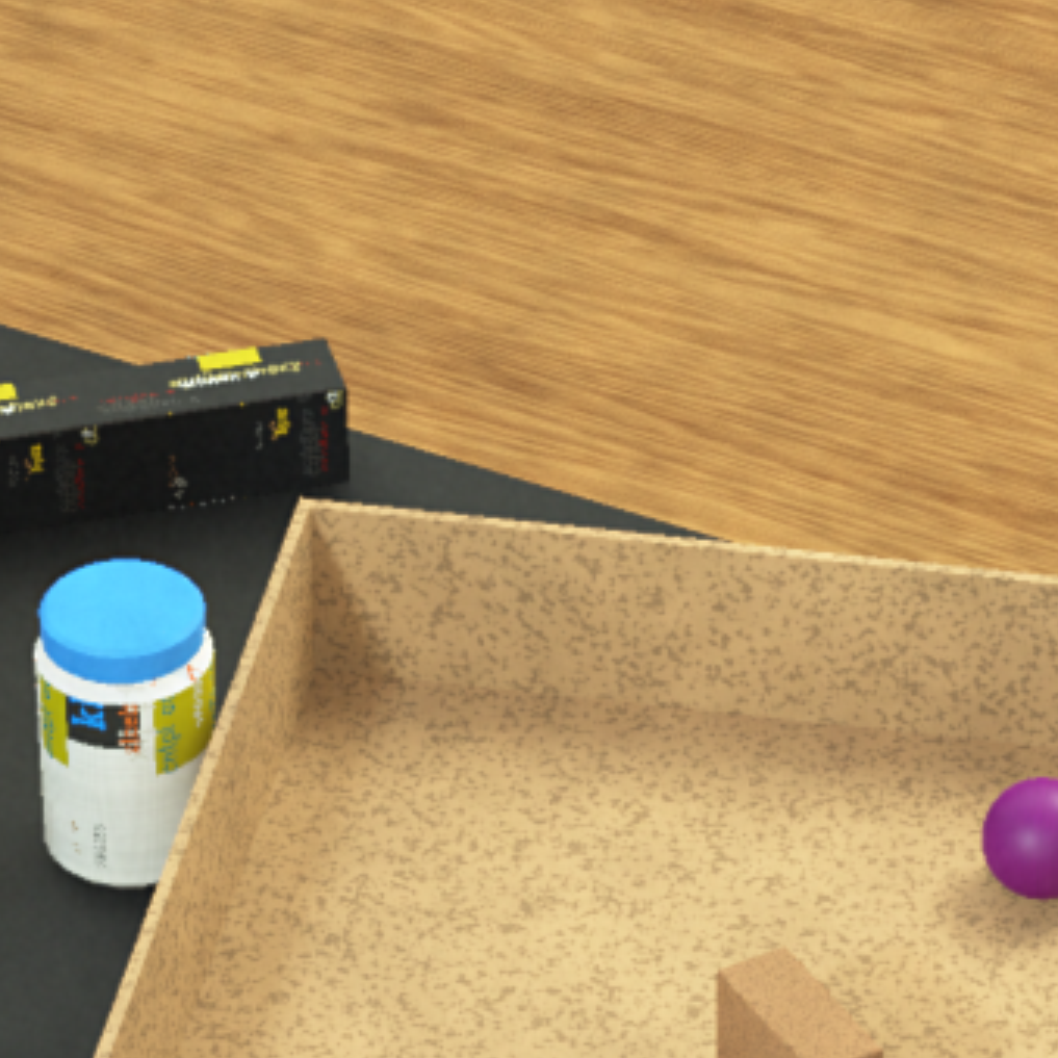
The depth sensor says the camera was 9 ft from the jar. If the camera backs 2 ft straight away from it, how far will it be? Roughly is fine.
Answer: 11 ft
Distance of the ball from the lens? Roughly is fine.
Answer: About 9 ft
